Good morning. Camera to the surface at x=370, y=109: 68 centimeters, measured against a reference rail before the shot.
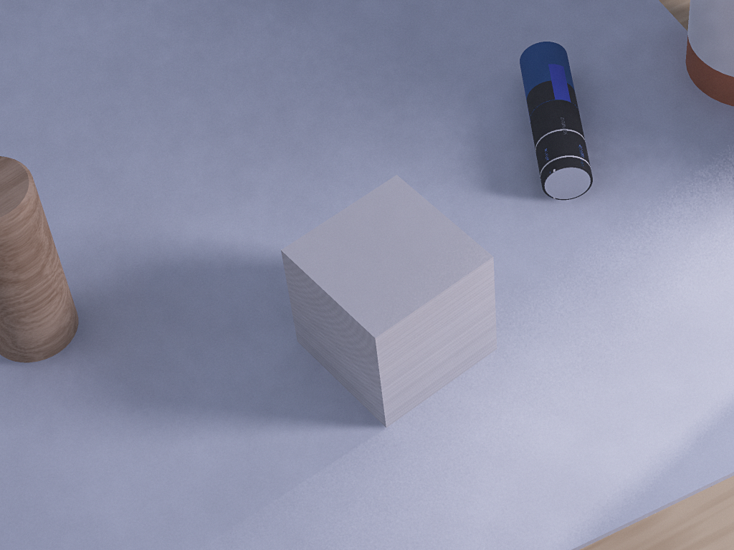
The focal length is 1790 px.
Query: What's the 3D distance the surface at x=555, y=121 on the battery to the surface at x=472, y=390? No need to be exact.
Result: Roughly 11 centimeters
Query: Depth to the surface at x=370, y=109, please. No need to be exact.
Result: 68 centimeters
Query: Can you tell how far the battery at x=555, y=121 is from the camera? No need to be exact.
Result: Roughly 64 centimeters
